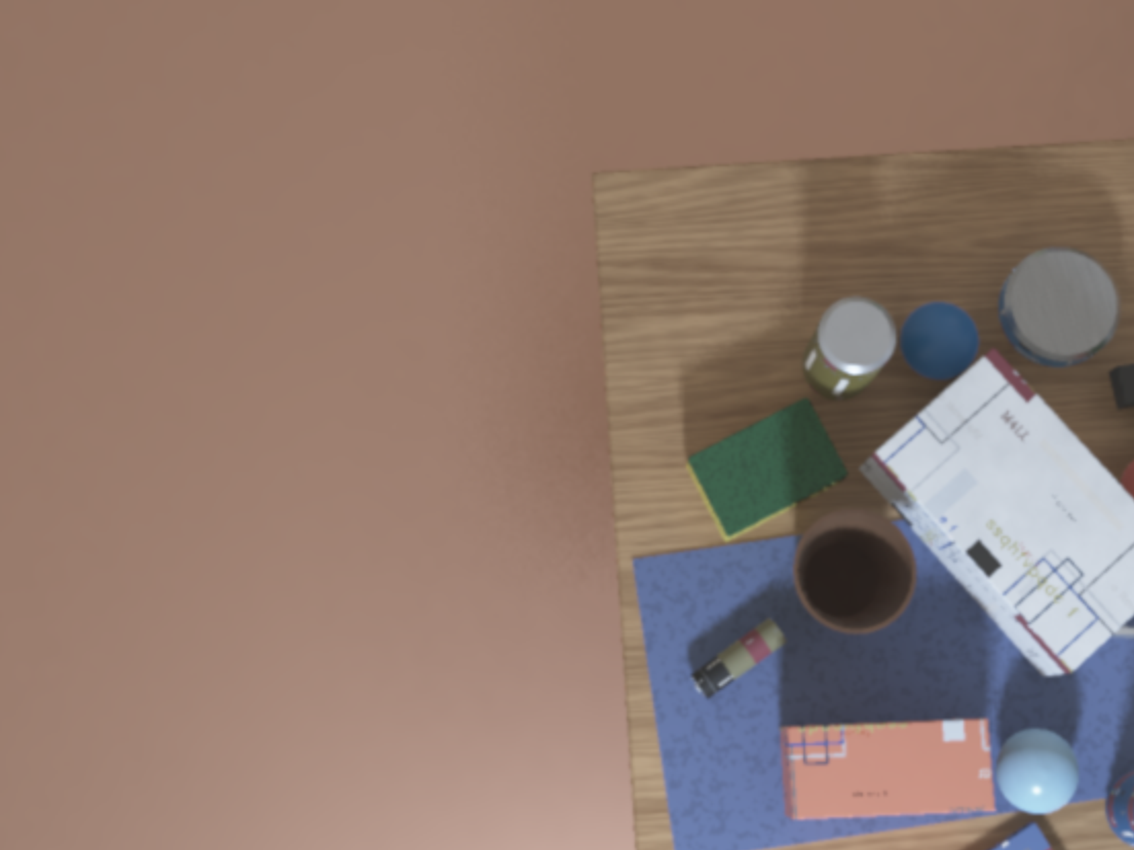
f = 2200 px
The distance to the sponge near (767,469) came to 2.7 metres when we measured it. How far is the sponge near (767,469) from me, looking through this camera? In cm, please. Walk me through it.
Depth ≈ 270.0 cm (given)
No estimate is needed, so the answer is 270.0 cm.
